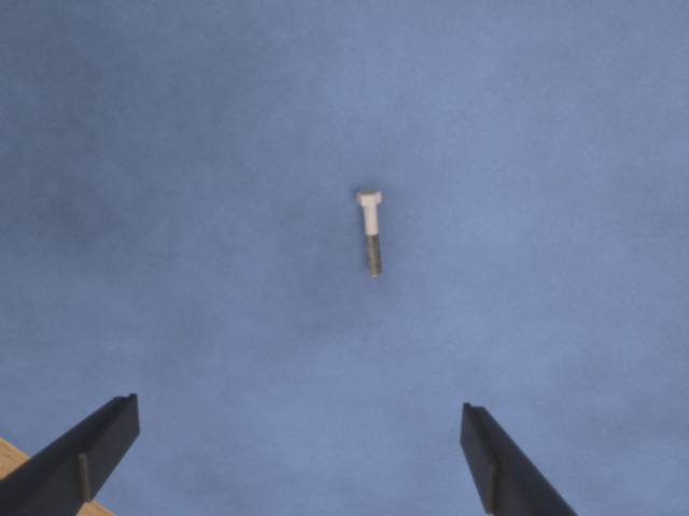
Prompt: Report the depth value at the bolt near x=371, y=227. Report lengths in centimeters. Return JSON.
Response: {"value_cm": 15.4}

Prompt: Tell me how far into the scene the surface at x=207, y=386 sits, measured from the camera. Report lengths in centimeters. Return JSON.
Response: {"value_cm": 20.1}

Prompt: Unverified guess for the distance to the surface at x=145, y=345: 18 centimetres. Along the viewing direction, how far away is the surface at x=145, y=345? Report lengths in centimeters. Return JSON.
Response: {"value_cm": 19.6}

